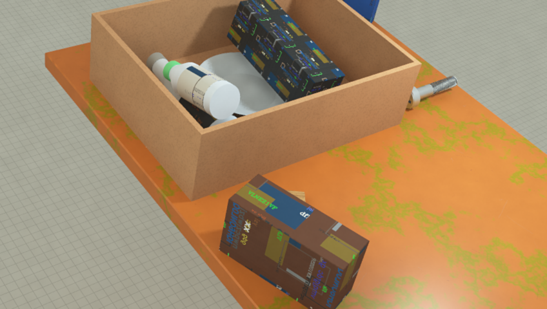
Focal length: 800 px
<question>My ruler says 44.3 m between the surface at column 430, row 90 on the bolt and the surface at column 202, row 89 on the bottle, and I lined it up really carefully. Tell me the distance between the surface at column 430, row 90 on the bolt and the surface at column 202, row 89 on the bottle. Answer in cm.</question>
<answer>It looks closer to 44.3cm, so I'd double-check that 44.3 m.</answer>
